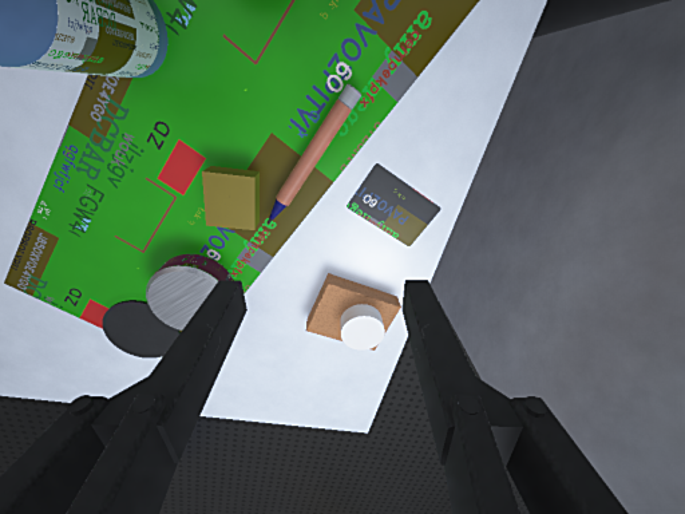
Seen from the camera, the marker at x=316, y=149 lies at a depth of 11 inches.
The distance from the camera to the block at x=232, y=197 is 11 inches.
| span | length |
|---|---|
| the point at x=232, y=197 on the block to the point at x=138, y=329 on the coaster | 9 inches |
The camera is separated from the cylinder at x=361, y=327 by 14 inches.
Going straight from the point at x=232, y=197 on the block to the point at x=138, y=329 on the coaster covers 9 inches.
